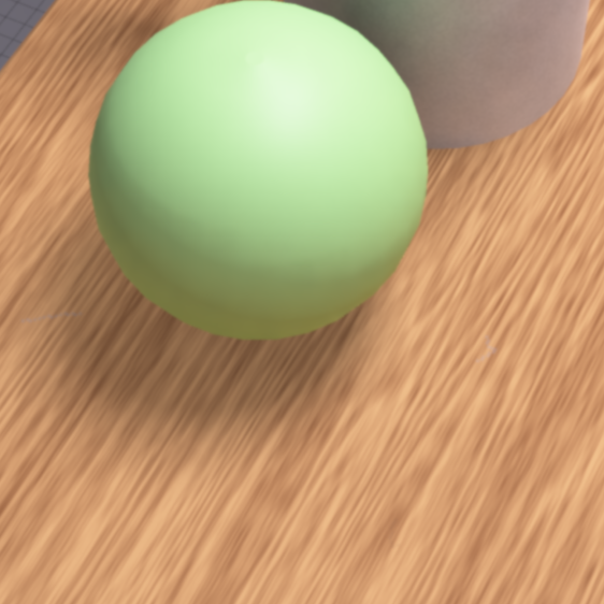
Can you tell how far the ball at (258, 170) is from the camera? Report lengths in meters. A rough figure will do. approx. 0.38 meters
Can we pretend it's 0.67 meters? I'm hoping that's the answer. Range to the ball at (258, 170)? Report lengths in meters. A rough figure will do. approx. 0.38 meters
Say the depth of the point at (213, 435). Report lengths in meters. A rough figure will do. approx. 0.42 meters
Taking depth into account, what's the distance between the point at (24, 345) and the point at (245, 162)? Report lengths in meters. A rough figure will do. approx. 0.08 meters
